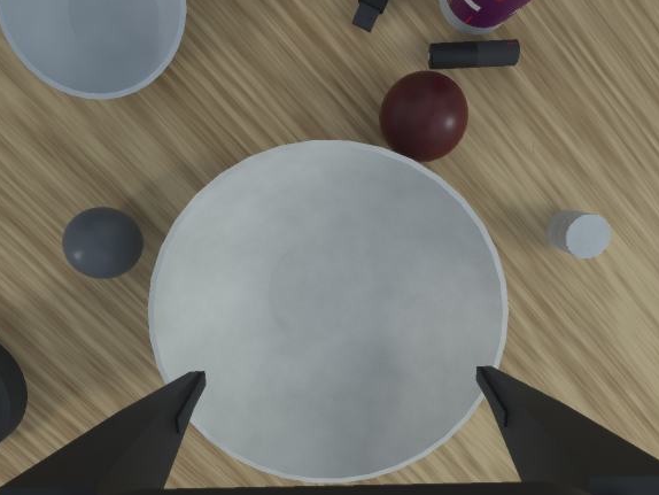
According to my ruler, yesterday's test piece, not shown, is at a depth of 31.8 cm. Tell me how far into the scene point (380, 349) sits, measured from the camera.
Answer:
30.5 cm
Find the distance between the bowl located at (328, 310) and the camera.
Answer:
30.3 cm
